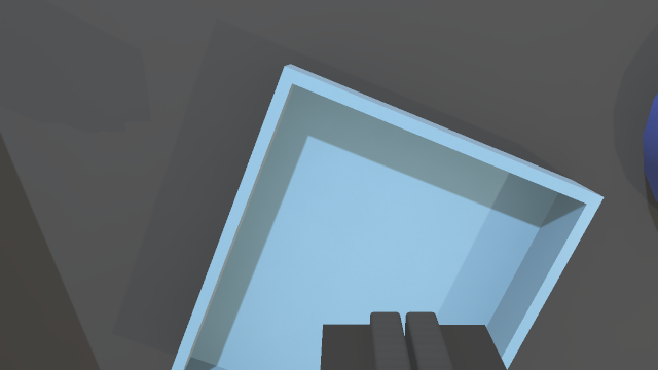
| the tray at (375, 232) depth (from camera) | 0.147 m |
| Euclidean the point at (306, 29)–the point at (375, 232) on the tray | 0.059 m |
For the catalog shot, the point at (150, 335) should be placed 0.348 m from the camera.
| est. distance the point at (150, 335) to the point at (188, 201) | 0.045 m |
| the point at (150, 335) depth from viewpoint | 0.159 m |
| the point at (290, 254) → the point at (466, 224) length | 0.051 m |
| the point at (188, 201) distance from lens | 0.148 m |
